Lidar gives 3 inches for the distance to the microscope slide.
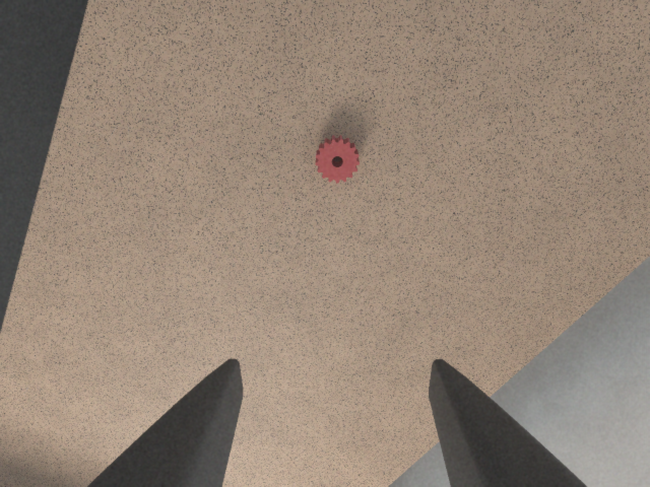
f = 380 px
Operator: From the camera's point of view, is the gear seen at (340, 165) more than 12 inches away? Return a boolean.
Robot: true
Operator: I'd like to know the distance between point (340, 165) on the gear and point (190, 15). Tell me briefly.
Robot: ~8 inches
